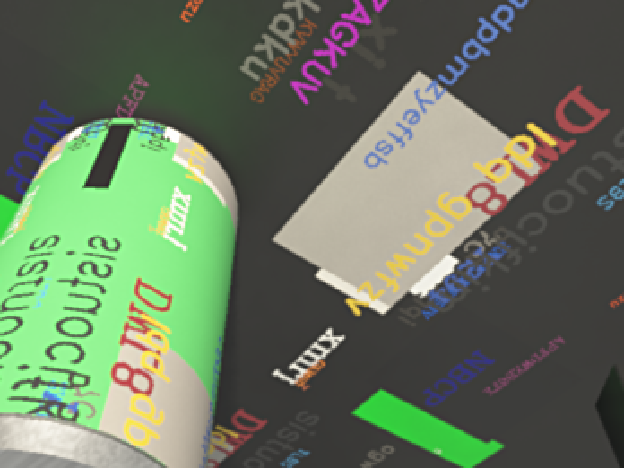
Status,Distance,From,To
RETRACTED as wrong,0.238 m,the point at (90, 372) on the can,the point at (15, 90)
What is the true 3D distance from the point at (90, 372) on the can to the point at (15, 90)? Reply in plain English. Straight-line distance, the point at (90, 372) on the can to the point at (15, 90): 0.115 m.
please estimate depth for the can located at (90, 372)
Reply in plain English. The z-distance from the camera to the can located at (90, 372) is 0.132 m.
